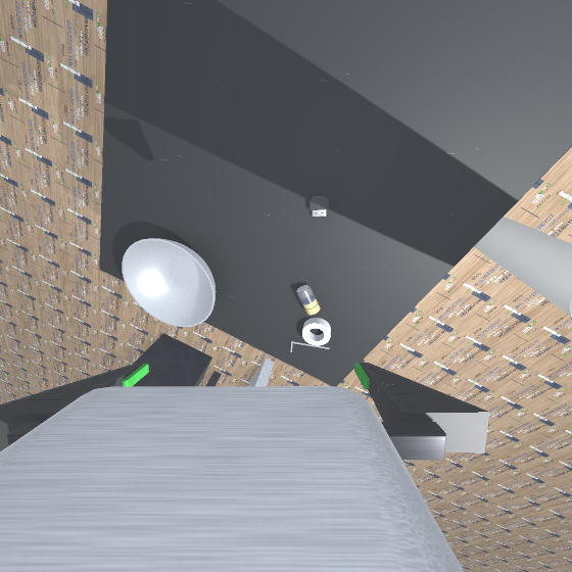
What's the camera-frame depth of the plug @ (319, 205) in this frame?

Its depth is about 36.2 centimeters.

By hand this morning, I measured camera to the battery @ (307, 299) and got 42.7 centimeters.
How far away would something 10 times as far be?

That comes to 427 centimeters.

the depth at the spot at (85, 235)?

That's 158 centimeters.

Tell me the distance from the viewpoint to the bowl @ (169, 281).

Depth: 49.6 centimeters.

